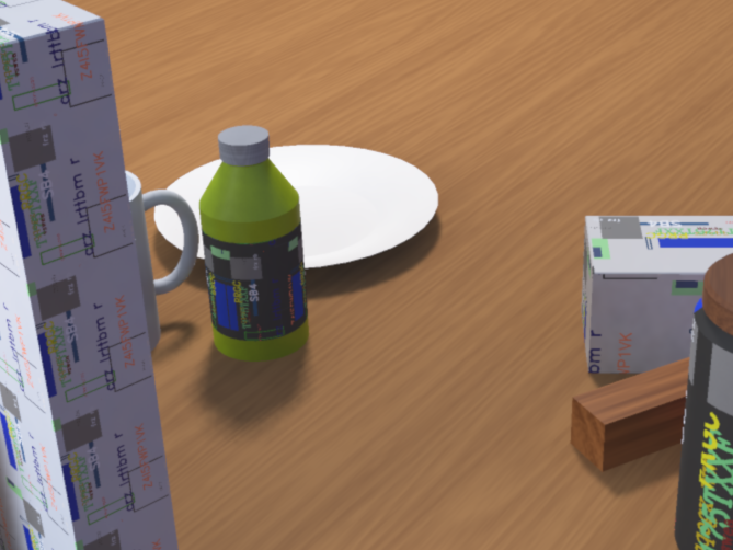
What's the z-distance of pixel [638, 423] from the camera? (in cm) Roughly 73.4 centimetres
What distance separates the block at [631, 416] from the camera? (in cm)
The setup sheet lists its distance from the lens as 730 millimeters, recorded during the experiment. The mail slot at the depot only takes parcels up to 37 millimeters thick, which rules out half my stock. 73 centimetres
